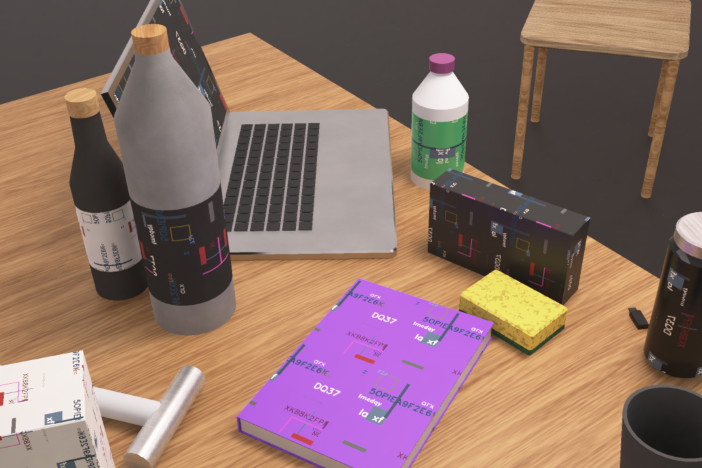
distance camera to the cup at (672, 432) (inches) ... 28
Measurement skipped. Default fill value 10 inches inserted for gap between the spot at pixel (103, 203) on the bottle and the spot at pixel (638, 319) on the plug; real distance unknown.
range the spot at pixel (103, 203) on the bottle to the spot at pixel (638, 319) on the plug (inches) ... 22
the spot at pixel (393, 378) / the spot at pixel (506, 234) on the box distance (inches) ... 8
